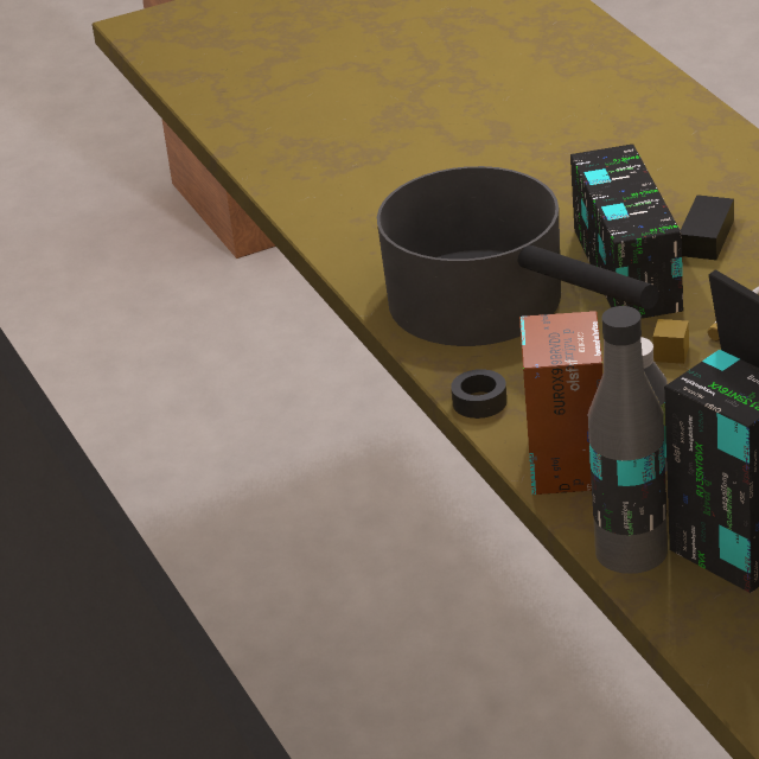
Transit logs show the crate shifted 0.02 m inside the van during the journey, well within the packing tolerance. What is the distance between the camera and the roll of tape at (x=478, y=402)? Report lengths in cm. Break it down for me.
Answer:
Physical span: about 4.8 cm
Edge pixels: (451, 396), (506, 391)
Span in the image = sqrt((506 - 451)^2 + (396 - 391)^2) = 55 px
Focal length: about 2500 px
Depth = focal length * physical span / span in the image = 2500 * 4.8 / 55 = 218.2 cm
